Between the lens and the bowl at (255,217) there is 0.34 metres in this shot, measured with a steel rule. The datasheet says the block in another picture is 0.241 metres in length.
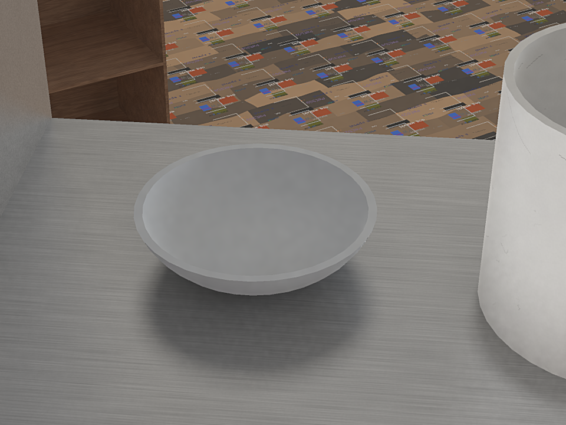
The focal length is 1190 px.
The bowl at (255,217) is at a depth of 0.34 metres.
